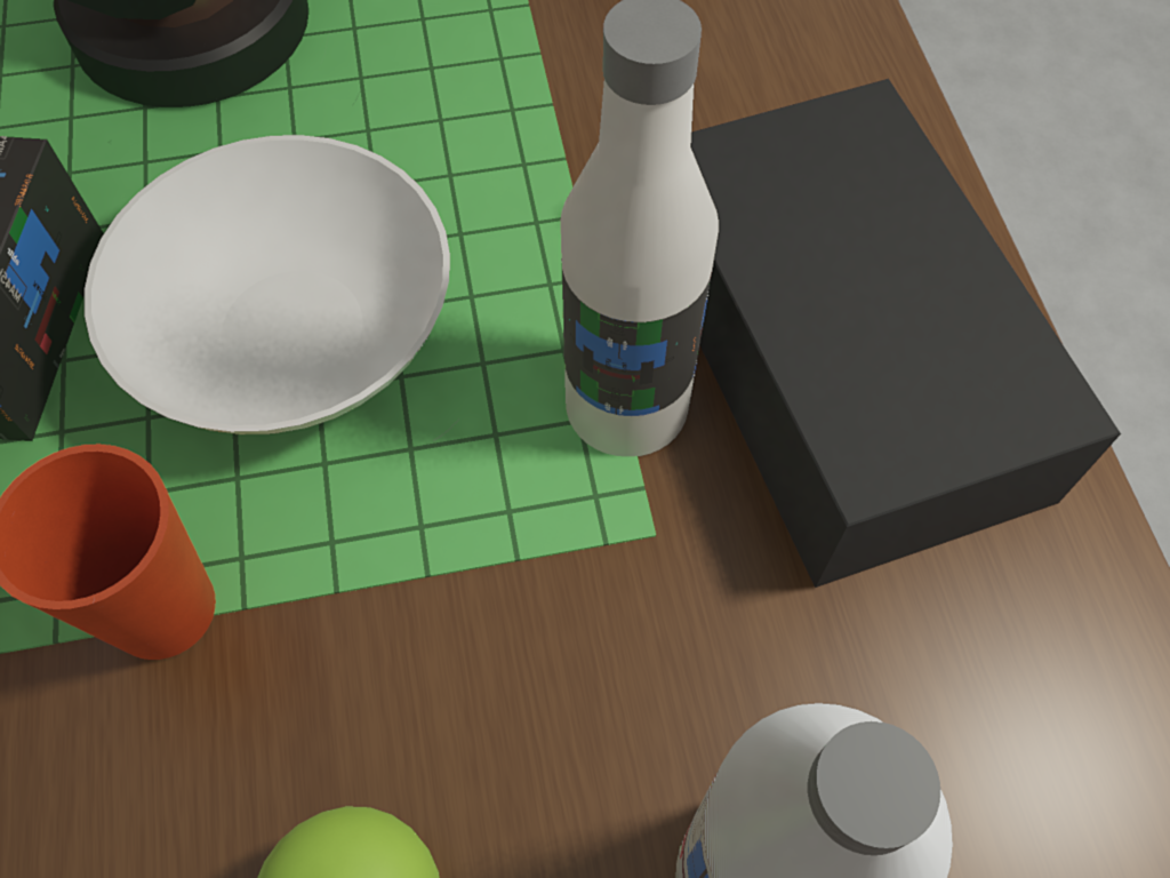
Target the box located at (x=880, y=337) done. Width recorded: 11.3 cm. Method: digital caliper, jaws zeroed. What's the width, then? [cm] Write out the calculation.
Actual span = 11.3 cm (as stated)
No estimate is needed, so the answer is 11.3 cm.
